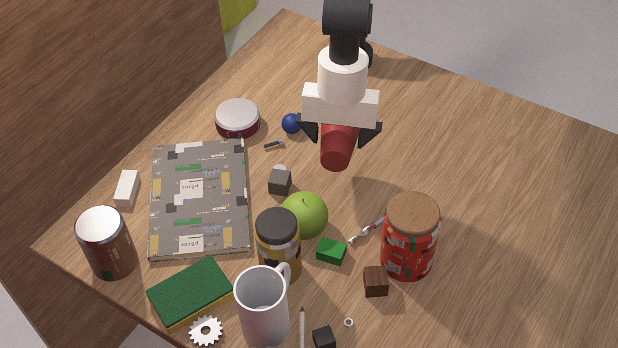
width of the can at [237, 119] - 8.4 cm.
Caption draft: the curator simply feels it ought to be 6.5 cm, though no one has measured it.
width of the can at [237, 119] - 8.4 cm.
